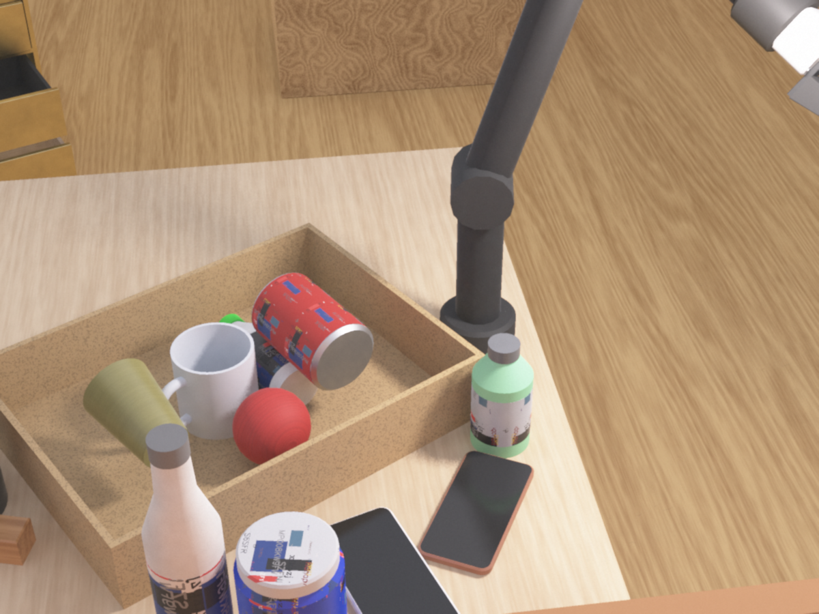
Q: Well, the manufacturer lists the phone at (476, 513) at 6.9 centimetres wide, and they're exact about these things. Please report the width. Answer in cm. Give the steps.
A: Physical size ~ 6.9 cm (as stated)
So the width is 6.9 cm.
